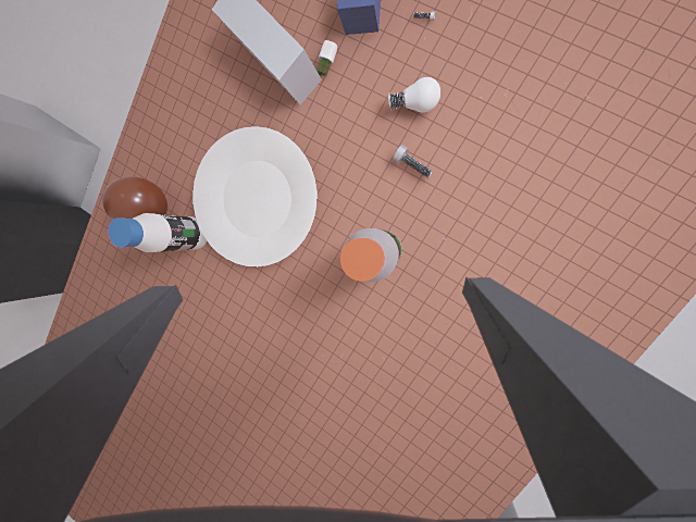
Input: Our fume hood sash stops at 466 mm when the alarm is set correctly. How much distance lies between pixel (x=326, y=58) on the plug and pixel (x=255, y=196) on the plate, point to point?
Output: Roughly 177 mm.
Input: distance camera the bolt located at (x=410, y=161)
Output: Roughly 300 mm.
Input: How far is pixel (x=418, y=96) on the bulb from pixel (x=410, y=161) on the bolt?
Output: Roughly 61 mm.
